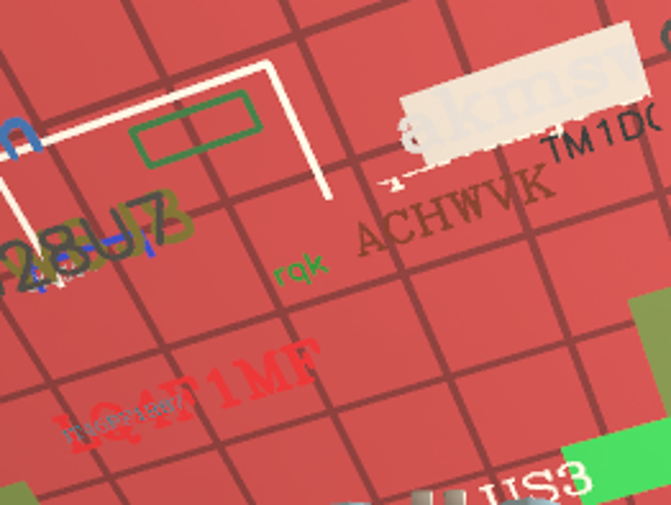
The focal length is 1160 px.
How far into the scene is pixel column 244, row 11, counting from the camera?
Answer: 0.366m
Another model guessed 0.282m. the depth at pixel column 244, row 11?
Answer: 0.366m
